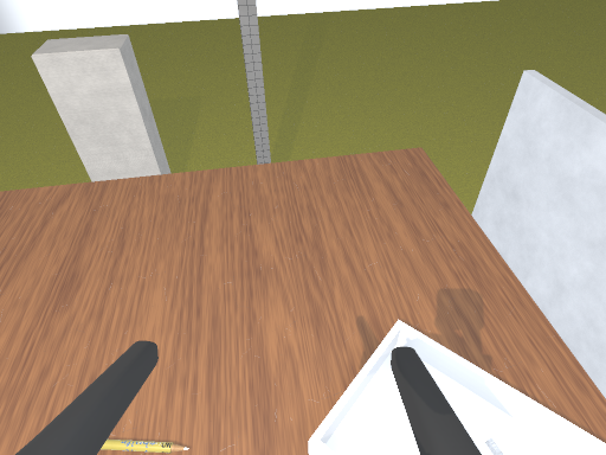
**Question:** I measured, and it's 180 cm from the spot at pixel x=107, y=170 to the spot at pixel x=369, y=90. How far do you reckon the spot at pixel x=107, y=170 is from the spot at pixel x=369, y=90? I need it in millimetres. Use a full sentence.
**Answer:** The vector from the spot at pixel x=107, y=170 to the spot at pixel x=369, y=90 has a length of 1800 millimetres.

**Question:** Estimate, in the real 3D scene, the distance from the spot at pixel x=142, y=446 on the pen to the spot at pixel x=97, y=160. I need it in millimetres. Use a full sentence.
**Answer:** The direct distance between the spot at pixel x=142, y=446 on the pen and the spot at pixel x=97, y=160 works out to 1329 millimetres.

